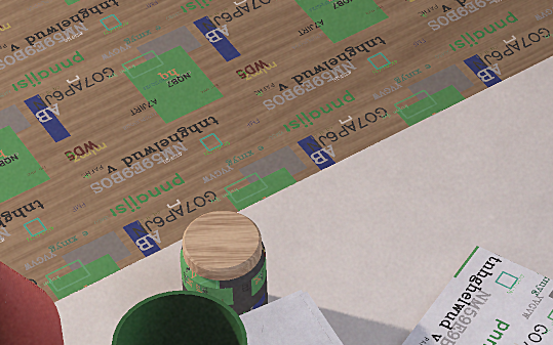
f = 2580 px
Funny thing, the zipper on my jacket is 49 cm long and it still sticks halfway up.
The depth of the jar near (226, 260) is 203 cm.
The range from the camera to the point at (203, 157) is 317 cm.
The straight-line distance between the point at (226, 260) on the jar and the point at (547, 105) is 39 cm.
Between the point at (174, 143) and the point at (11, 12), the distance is 32 cm.
